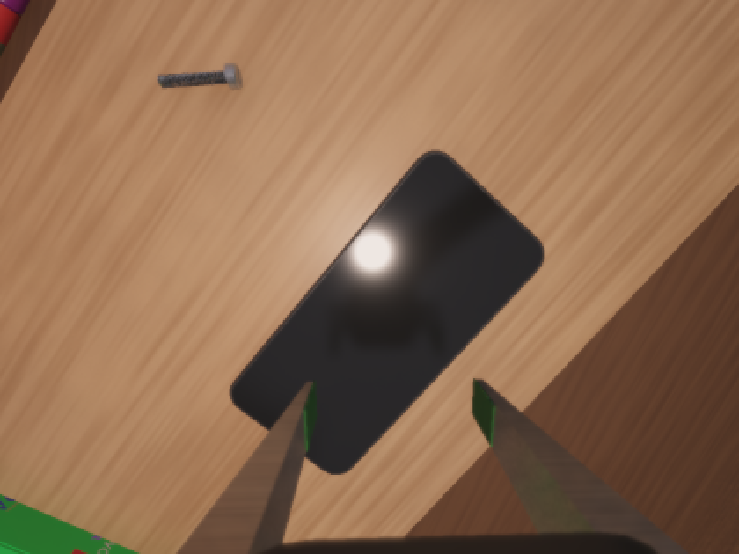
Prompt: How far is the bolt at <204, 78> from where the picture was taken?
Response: 14 centimeters

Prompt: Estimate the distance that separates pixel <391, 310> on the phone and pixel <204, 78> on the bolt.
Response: 13 centimeters

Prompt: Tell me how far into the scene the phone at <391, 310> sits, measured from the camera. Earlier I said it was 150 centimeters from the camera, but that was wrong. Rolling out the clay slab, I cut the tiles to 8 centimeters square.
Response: 15 centimeters

